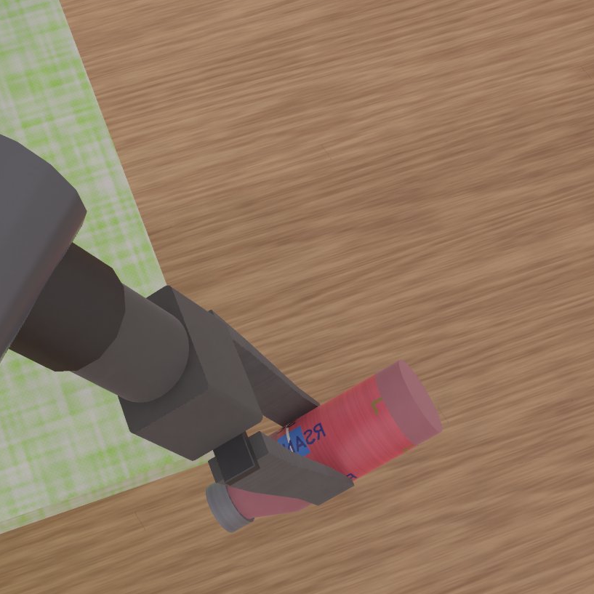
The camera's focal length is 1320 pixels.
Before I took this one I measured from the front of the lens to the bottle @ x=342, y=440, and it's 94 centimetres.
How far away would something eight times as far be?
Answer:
752 centimetres
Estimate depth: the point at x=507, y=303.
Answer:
Approx. 223.4 centimetres
